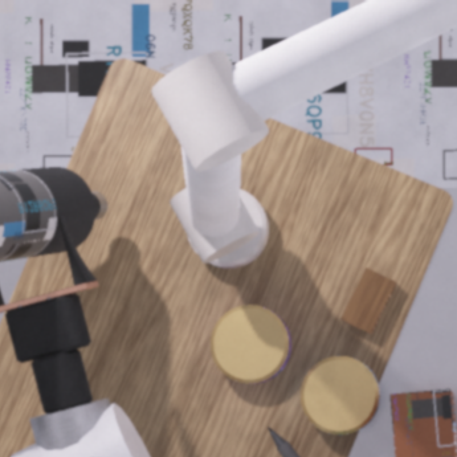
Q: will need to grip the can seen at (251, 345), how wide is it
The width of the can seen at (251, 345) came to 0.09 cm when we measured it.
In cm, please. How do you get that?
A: 0.09 cm can't be right, so I'll go by the picture.
Depth ≈ 215.9 cm
Endpoints: (211, 344), (290, 344)
Size in the image = 290 − 211 = 79 px
Focal length ≈ 2010 px
Actual size = depth × size in the image / focal length = 215.9 × 79 / 2010 = 8.5 cm
